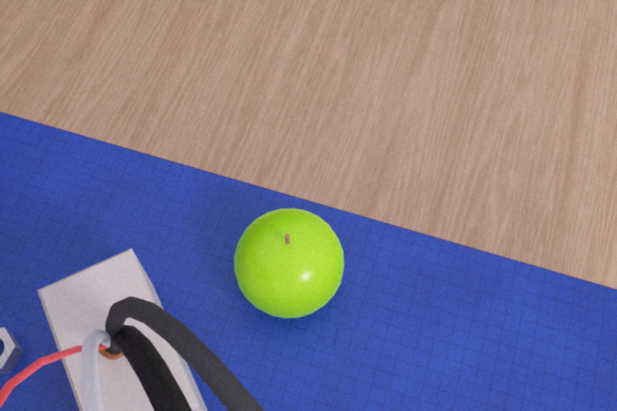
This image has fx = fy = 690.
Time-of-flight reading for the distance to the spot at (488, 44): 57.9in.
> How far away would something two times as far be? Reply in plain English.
Going by the figure you gave, it's 115.8in.
